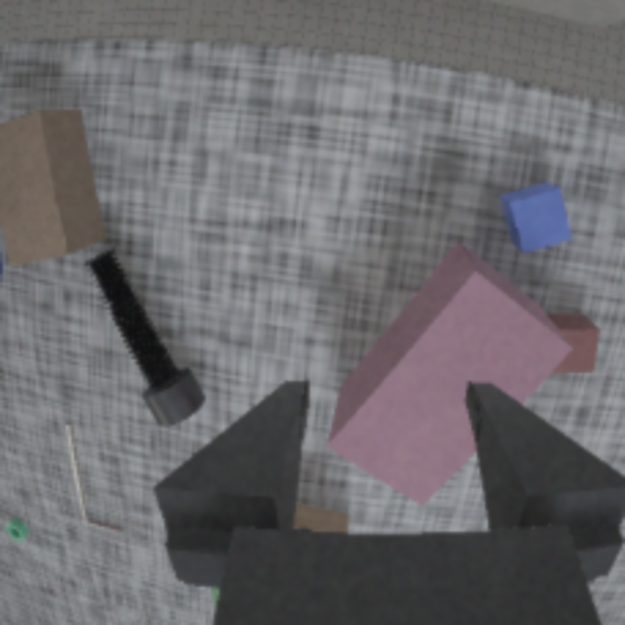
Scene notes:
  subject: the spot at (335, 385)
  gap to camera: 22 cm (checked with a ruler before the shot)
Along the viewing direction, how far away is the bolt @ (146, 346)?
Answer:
21 cm
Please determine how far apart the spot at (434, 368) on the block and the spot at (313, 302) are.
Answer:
6 cm
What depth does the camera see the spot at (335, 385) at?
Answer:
22 cm
